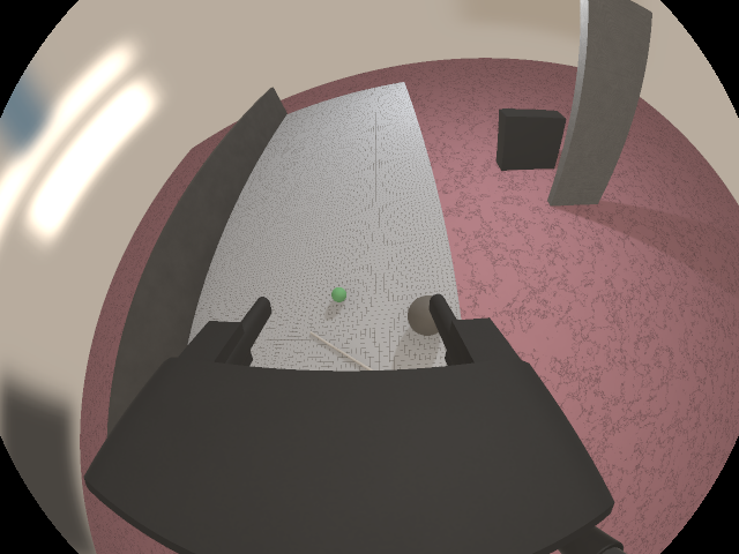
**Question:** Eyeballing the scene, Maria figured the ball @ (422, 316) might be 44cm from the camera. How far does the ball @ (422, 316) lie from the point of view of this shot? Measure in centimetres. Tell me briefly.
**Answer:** Approximately 35cm.

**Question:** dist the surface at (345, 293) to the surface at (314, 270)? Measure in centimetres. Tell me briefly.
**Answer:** Roughly 11cm.

